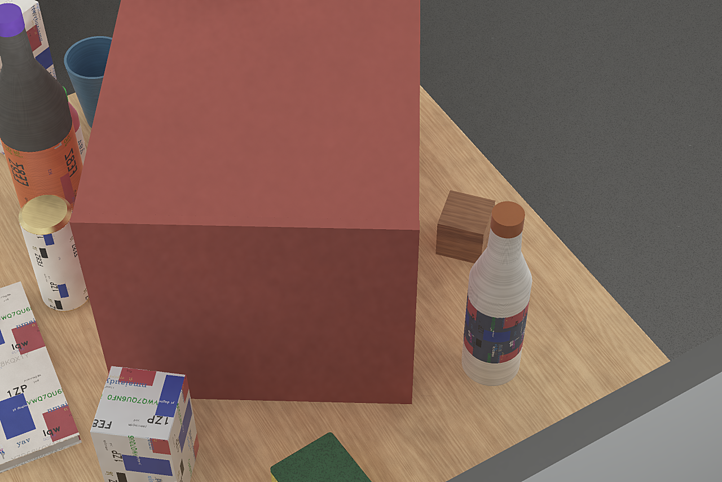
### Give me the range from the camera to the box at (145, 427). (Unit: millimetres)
approximately 1190 mm

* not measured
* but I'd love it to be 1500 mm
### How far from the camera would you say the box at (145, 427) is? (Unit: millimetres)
approximately 1190 mm

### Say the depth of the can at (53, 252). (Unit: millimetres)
approximately 1351 mm

